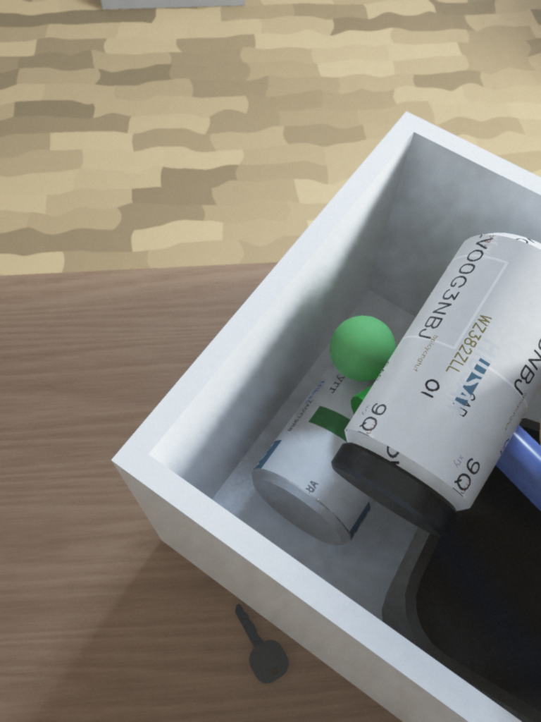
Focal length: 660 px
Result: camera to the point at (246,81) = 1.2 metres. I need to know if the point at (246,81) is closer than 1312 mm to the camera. Yes
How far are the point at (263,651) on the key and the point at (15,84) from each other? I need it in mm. 1173 mm
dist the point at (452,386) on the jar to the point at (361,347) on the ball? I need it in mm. 61 mm
